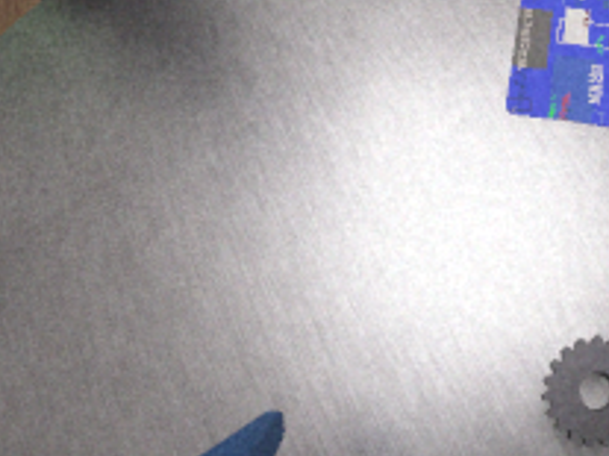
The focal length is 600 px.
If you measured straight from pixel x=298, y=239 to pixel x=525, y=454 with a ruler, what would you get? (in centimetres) about 9.4 centimeters
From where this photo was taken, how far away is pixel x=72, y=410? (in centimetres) about 20.4 centimeters
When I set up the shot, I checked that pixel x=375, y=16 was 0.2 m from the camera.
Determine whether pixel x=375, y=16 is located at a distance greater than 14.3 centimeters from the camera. yes
